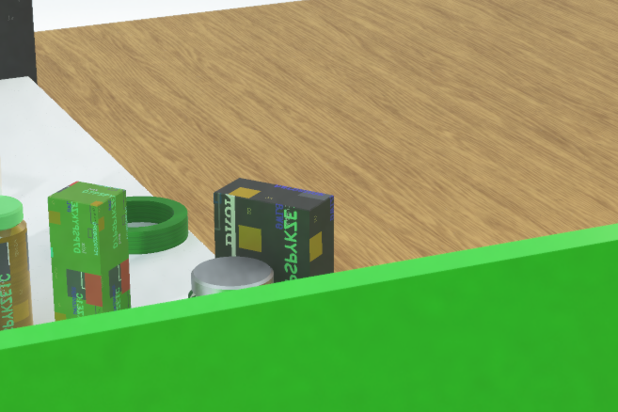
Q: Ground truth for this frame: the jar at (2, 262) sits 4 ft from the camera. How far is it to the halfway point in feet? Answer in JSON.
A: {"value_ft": 2}
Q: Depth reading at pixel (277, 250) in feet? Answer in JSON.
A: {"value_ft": 3.7}
